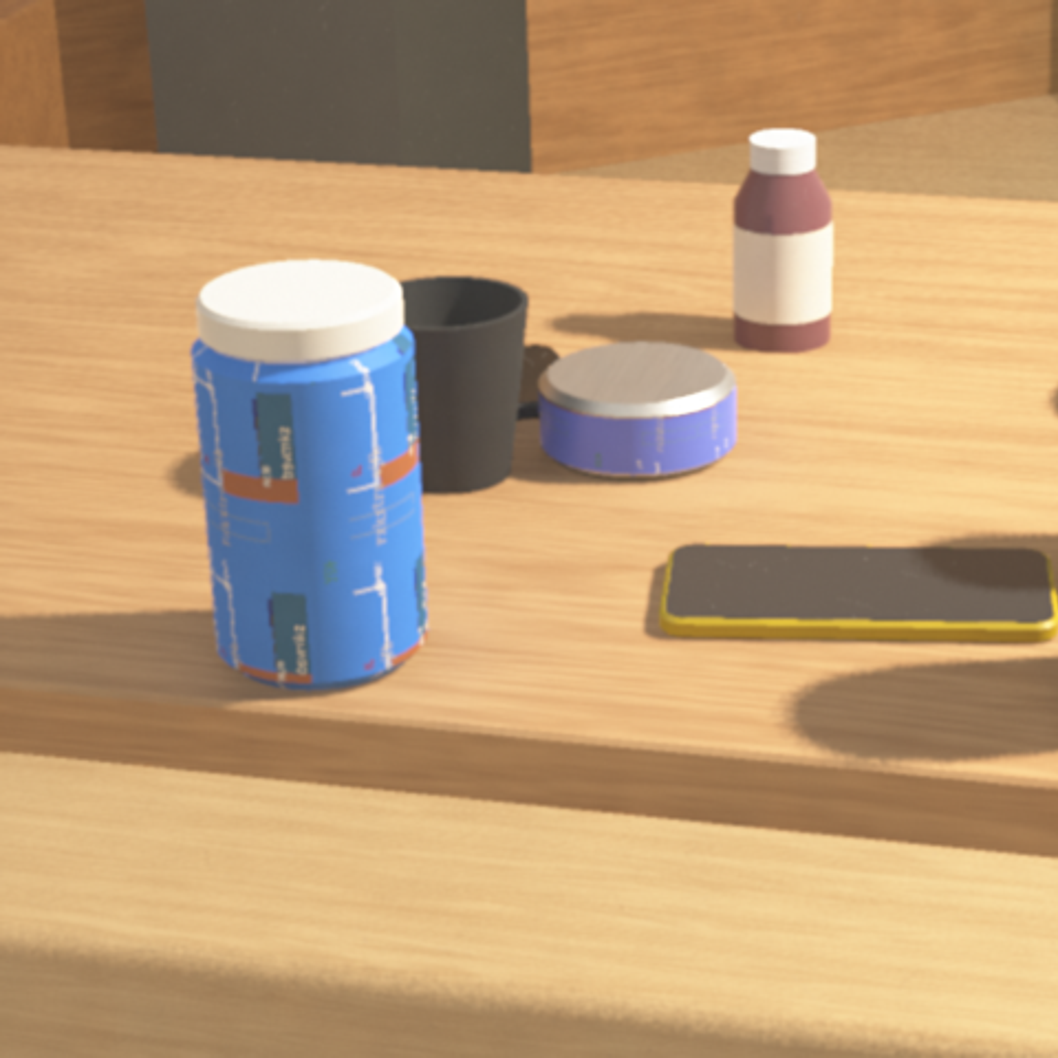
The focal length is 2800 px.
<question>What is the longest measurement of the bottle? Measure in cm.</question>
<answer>10.4 cm</answer>
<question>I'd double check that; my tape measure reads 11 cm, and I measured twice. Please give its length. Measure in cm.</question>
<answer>11 cm</answer>
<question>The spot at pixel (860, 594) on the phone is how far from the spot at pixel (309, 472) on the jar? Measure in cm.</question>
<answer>23.2 cm</answer>
